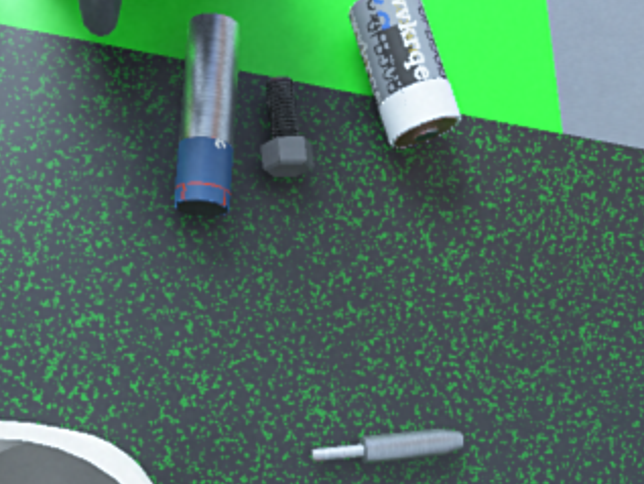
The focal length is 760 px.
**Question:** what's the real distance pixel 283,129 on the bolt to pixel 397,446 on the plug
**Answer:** 0.115 m.

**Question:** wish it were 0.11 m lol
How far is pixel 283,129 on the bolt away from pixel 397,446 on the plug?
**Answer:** 0.115 m.

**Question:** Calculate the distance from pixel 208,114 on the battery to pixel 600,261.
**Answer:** 0.159 m.

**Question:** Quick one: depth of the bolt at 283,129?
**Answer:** 0.268 m.

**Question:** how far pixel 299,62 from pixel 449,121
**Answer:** 0.06 m.

